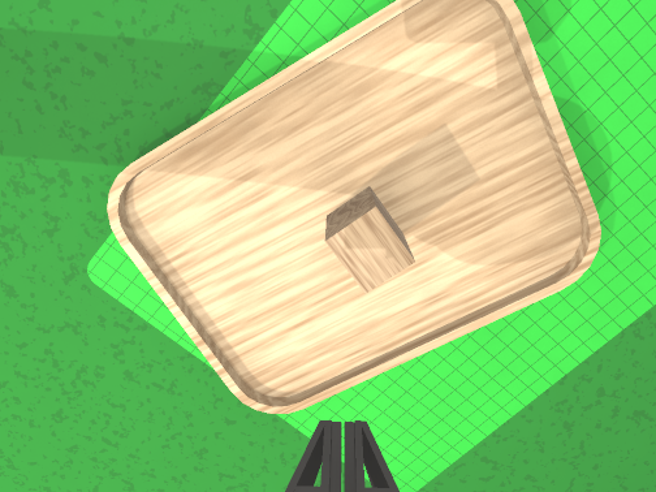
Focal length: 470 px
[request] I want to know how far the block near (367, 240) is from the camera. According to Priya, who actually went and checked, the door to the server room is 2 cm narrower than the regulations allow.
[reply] Roughly 23 cm.
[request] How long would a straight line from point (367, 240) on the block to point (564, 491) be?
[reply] Roughly 27 cm.
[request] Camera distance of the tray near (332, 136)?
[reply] Roughly 26 cm.
